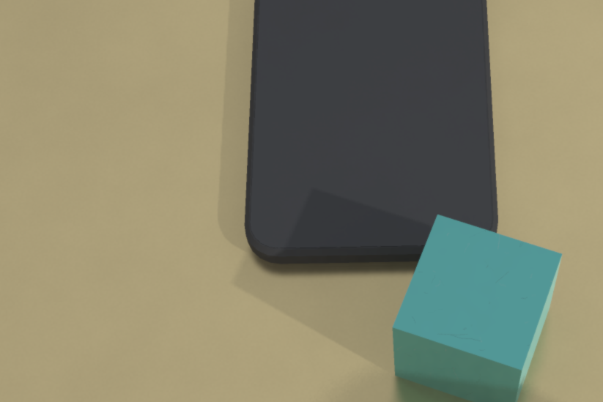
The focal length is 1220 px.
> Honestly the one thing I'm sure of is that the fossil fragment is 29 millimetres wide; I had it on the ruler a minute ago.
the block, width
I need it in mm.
I'd estimate 37 millimetres.
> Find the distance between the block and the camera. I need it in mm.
Roughly 324 millimetres from the viewpoint.
